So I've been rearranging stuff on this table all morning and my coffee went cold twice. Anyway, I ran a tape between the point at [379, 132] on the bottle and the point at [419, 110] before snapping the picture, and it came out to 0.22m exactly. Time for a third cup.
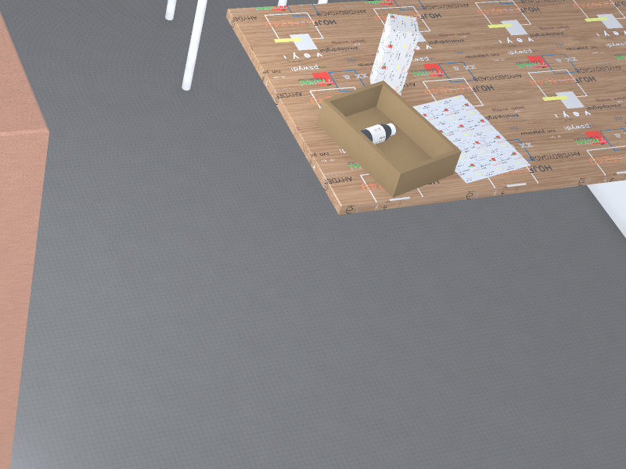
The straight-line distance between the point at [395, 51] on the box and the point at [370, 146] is 0.33m.
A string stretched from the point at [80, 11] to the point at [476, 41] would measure 1.53m.
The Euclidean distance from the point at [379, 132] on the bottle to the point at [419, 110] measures 0.22m.
